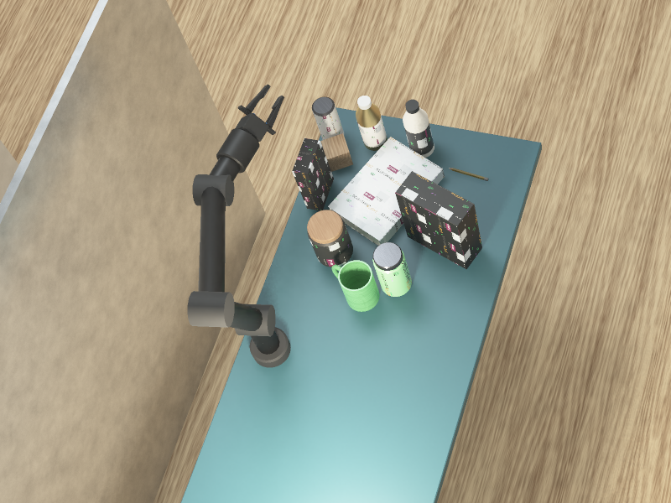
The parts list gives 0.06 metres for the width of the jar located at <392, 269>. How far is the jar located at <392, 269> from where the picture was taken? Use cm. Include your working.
True span = 6.0 cm, as given
Edges: (377, 274), (406, 264)
Span in pixels = sqrt((406 - 377)**2 + (274 - 264)**2) = 31 px
Focal length ~ 1310 px
Depth = focal length * true span / span in pixels = 1310 * 6.0 / 31 = 253.5 cm
